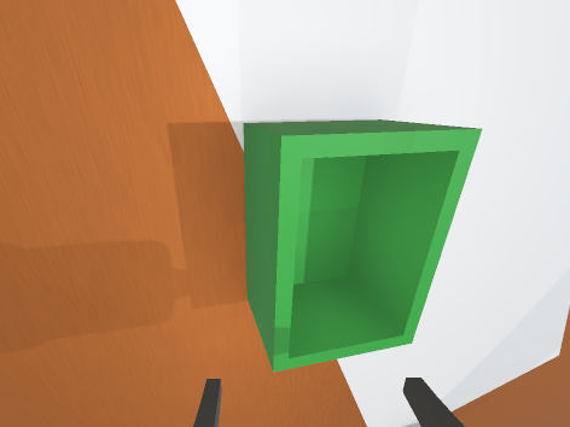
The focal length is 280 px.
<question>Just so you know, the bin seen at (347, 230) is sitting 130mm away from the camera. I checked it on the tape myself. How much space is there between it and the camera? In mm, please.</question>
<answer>130mm</answer>
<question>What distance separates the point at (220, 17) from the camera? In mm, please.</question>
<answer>approx. 89mm</answer>
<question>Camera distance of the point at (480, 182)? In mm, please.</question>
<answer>approx. 149mm</answer>
